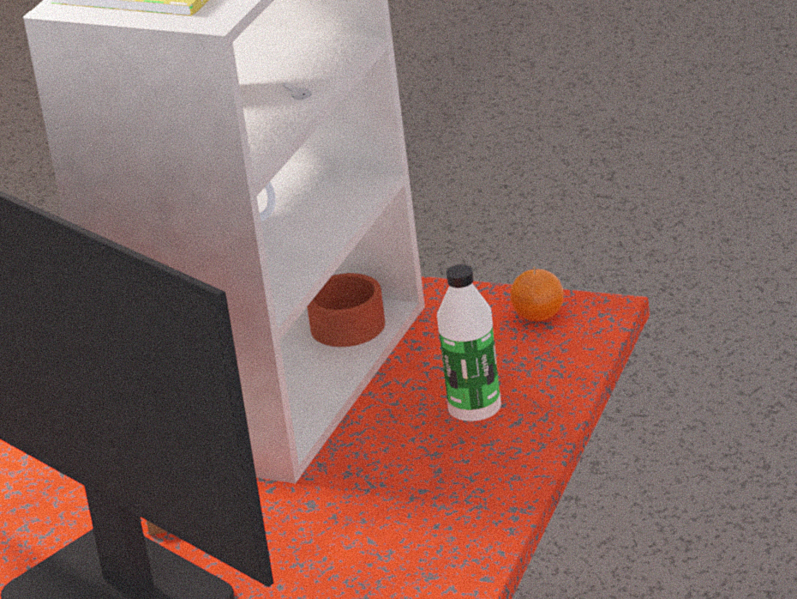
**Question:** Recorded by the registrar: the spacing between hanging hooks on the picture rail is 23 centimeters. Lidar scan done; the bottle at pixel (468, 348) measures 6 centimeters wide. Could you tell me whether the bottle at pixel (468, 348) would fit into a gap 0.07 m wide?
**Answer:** Yes

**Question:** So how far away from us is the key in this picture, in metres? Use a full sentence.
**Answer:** The depth of the key is 2.9 m.

